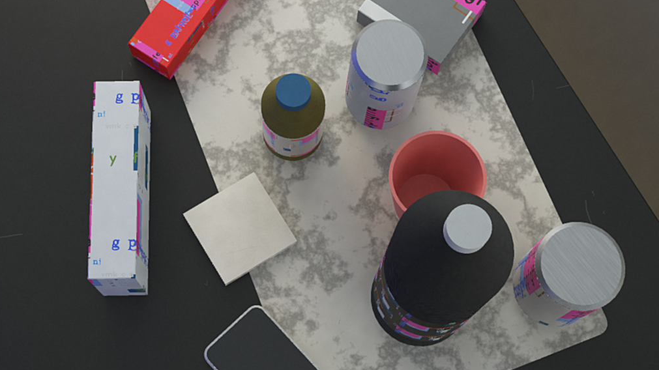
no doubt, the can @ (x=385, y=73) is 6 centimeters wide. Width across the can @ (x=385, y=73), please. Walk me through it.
Physical span = 6.0 cm (from the question)
Answer: 6.0 cm
